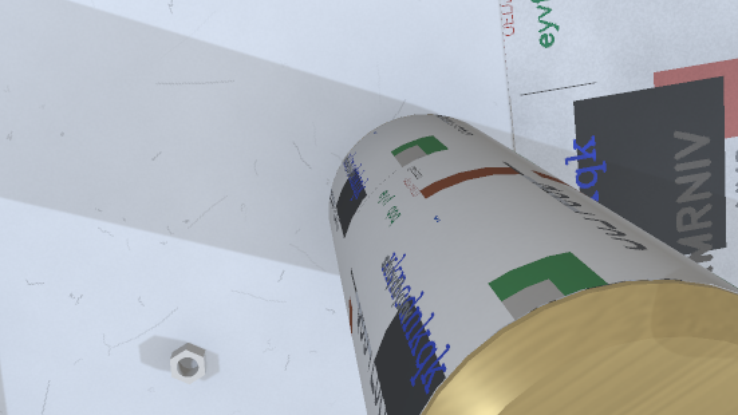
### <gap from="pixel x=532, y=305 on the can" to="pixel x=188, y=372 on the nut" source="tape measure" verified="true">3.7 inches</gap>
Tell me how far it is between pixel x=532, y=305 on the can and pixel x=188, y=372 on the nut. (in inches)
3.7 inches

